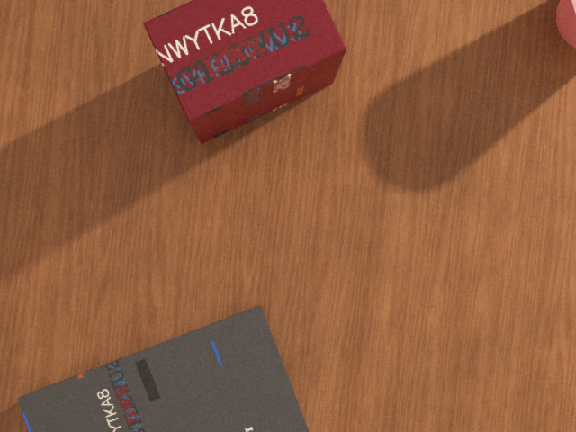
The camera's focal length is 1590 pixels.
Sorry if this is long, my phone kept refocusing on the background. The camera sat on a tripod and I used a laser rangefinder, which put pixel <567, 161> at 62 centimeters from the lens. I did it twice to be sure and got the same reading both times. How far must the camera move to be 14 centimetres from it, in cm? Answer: 48
